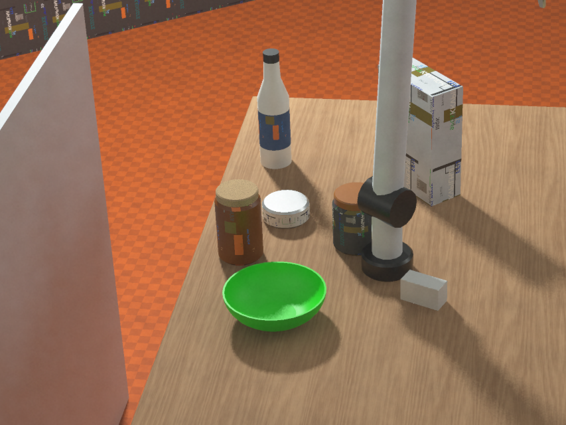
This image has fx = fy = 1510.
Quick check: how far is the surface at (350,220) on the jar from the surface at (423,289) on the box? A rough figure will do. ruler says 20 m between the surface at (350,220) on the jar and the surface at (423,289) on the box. I think there's been a mix-up: it looks like 20 centimetres, not 20 m.
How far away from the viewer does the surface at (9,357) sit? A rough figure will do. 274 centimetres
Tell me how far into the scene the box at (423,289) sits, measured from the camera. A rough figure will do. 245 centimetres
